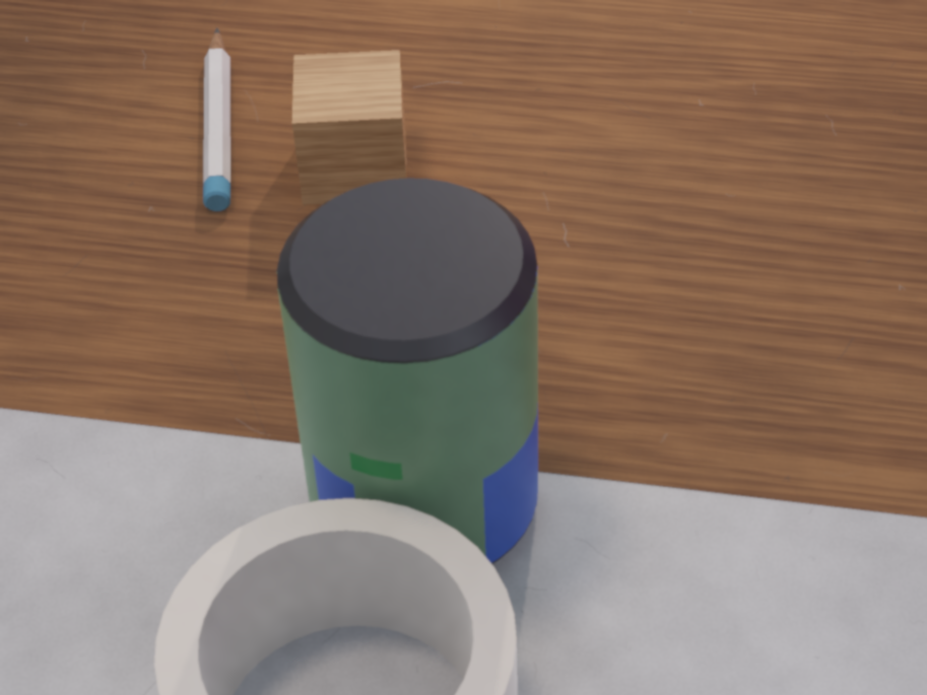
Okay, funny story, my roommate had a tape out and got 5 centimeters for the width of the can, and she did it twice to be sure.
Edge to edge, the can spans 5 centimeters.
